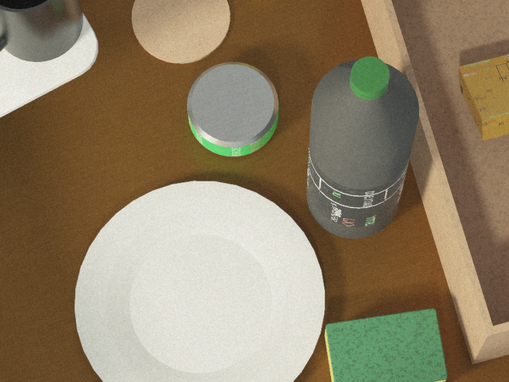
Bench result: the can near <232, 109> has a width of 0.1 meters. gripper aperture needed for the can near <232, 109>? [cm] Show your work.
True size = 10.0 cm (given)
Answer: 10.0 cm
